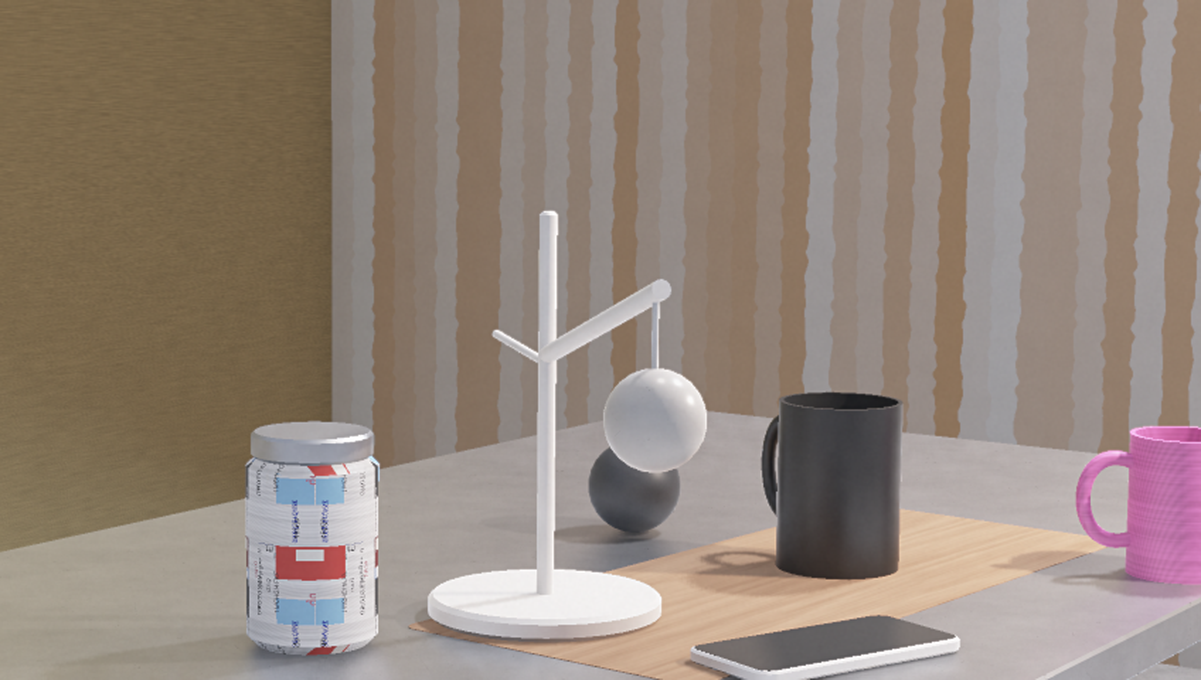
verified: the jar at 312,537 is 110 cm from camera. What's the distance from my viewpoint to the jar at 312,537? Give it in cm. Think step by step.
Depth = 110.0 cm (given)
No estimate is needed, so the answer is 110.0 cm.
